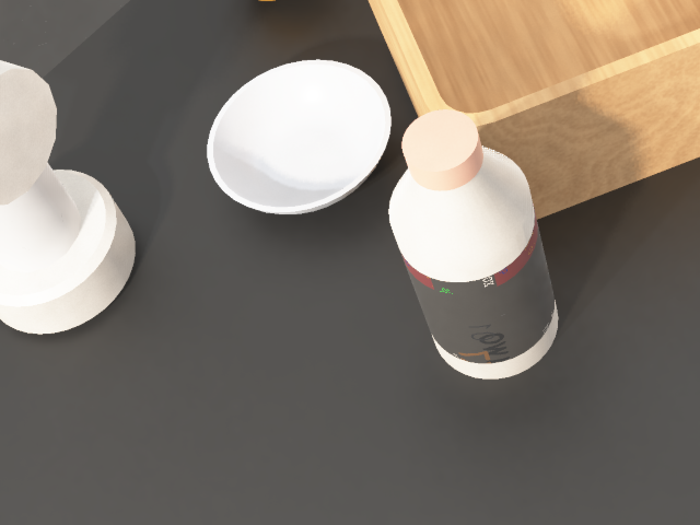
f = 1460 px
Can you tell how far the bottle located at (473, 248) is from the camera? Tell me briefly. Roughly 22.9 inches from the viewpoint.
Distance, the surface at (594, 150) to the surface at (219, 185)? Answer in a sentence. That's roughly 7.4 inches.
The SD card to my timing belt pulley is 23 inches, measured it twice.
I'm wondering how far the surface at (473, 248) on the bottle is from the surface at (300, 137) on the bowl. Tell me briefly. About 8.1 inches.
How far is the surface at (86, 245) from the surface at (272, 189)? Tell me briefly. About 3.9 inches, straight-line.
